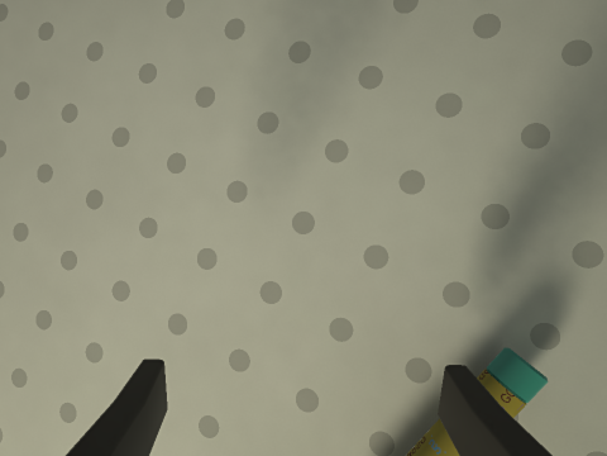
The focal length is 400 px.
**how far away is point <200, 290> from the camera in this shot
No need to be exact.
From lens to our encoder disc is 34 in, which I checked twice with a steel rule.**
approximately 8 in

